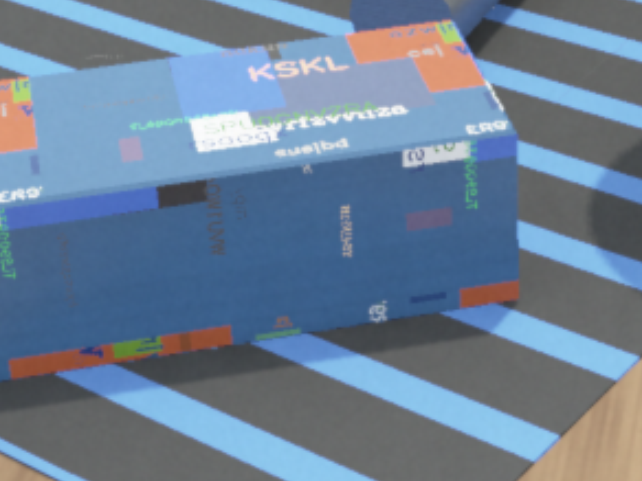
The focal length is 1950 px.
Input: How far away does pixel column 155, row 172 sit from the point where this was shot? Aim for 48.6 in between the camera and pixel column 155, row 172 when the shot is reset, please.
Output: 13.7 in.
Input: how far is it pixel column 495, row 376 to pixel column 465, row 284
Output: 0.9 in.
